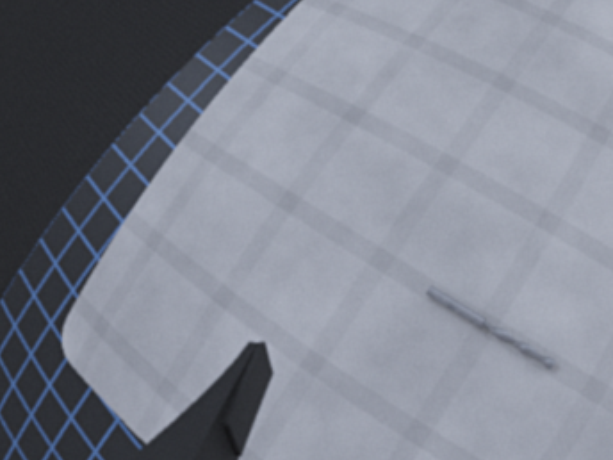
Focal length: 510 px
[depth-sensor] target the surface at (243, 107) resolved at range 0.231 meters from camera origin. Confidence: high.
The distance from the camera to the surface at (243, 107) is 0.231 meters.
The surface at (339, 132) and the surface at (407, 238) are 0.056 meters apart.
